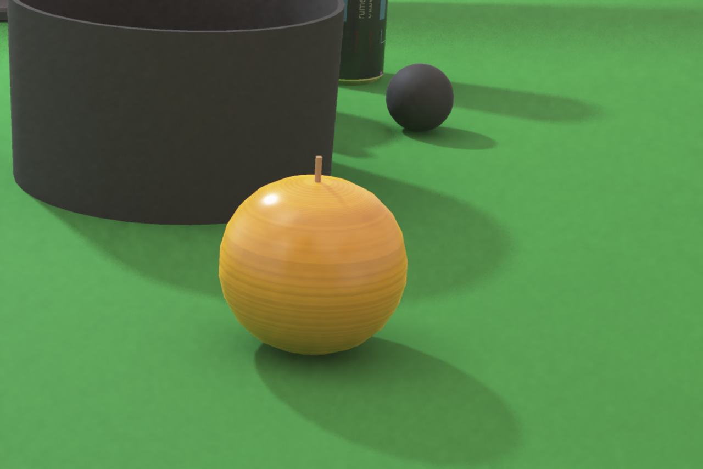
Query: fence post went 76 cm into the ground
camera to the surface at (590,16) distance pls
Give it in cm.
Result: 136 cm
